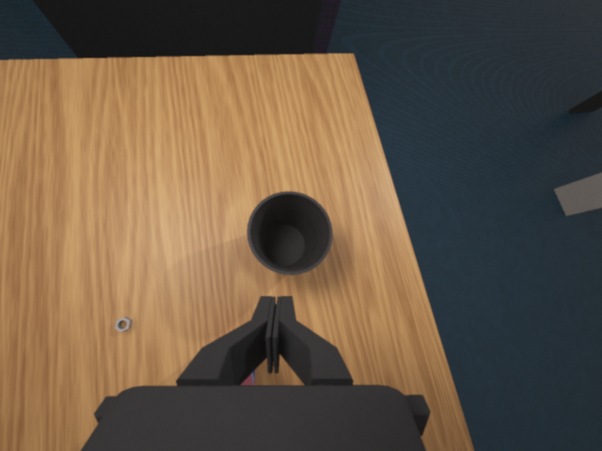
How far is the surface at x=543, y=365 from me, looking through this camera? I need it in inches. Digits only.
51.7
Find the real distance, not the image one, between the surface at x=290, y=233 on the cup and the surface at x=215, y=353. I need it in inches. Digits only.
8.9
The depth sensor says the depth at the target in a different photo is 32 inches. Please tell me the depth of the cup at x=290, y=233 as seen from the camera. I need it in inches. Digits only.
12.2
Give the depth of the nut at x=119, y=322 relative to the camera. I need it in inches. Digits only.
10.1
